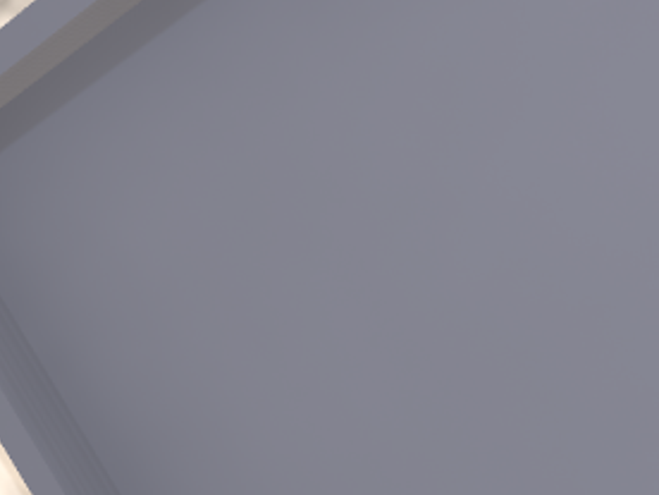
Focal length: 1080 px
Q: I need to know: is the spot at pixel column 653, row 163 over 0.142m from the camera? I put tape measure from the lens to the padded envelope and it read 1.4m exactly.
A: Yes
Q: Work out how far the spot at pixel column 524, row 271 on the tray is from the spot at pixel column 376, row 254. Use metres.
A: Approx. 0.03m
